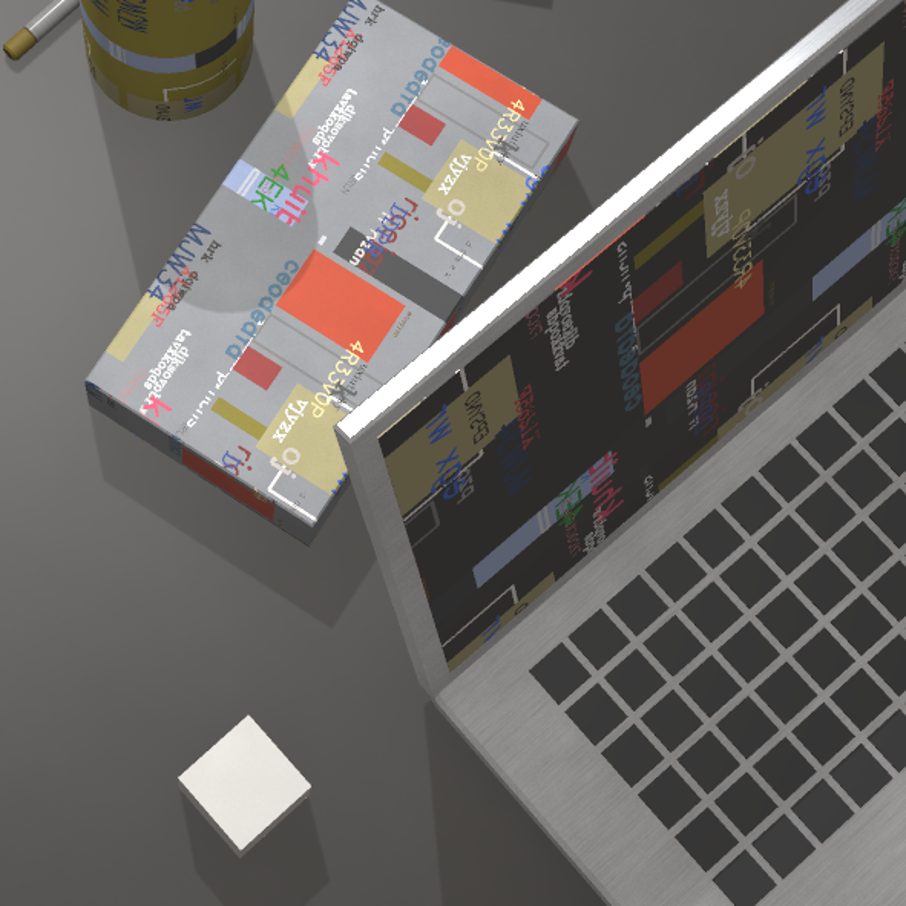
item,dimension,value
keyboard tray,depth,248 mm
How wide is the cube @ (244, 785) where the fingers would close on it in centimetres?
3.4

